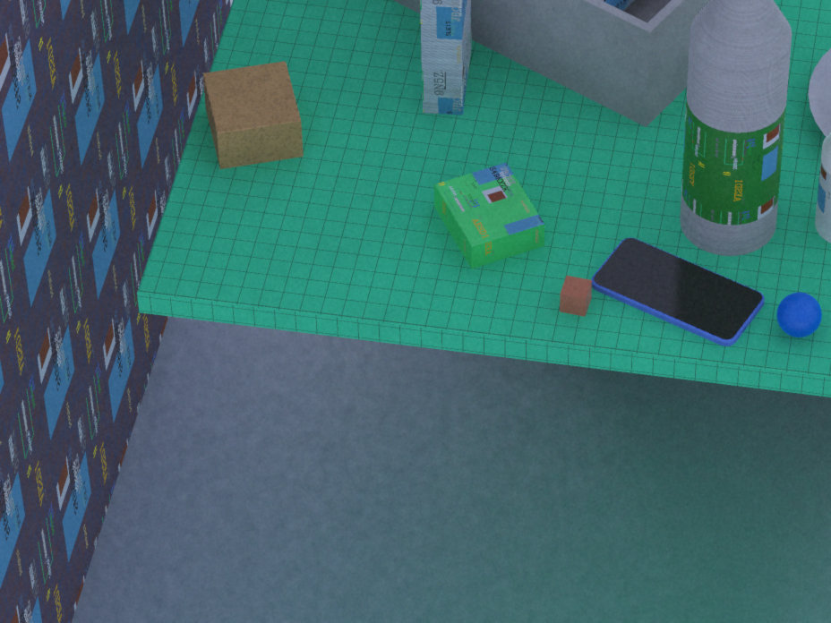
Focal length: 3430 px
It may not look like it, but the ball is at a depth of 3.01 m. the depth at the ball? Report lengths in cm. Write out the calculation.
Depth ≈ 301.0 cm (from the question)
So the depth is 301.0 cm.
